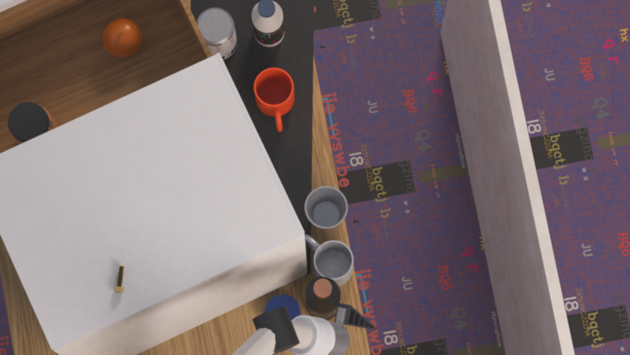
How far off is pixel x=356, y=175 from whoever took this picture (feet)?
13.3 feet
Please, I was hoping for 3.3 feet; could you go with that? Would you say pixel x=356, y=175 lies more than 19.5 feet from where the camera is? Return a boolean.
false
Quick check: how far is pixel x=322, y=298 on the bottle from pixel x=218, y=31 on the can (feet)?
1.7 feet
